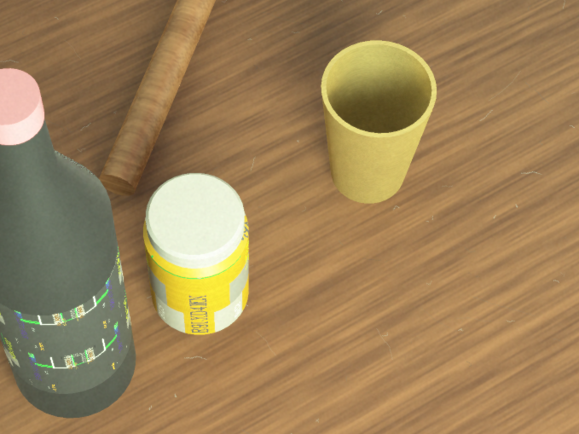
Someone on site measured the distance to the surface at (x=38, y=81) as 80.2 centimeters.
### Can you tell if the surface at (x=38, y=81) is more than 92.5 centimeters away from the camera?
no

